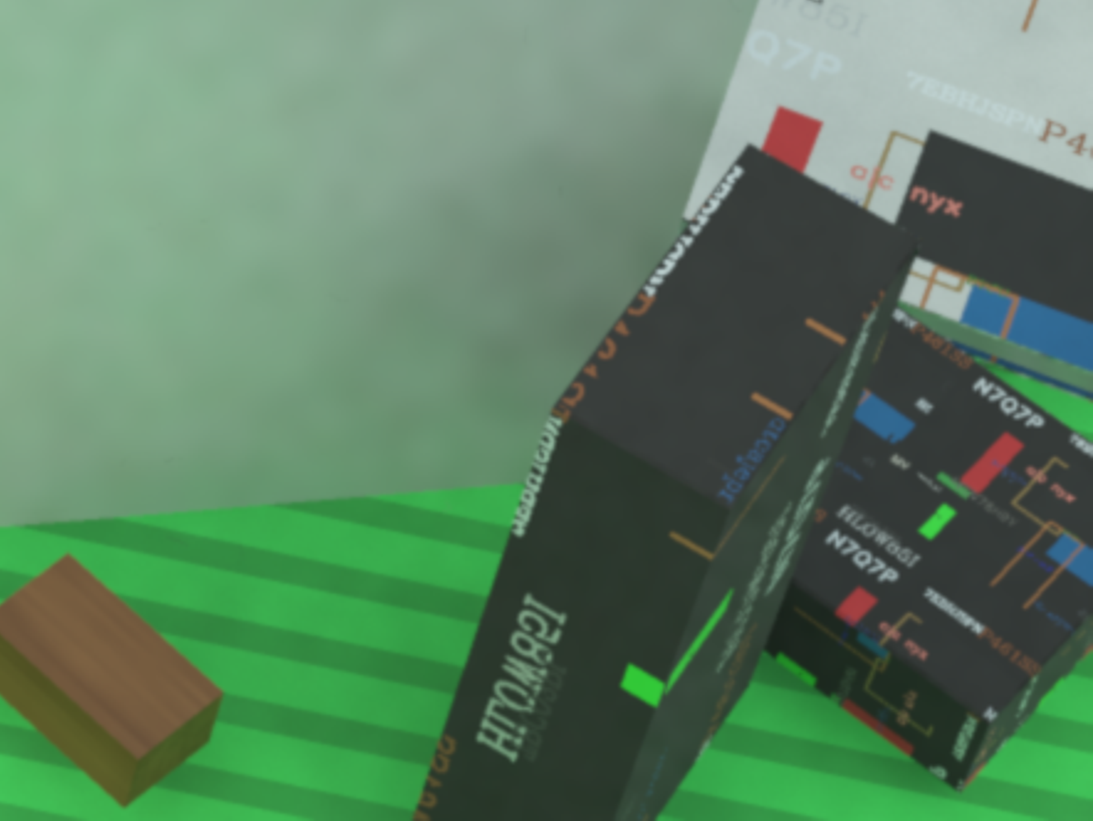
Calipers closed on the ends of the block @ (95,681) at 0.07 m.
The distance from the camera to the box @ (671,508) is 2.19 m.
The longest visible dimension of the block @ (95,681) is 0.07 m.
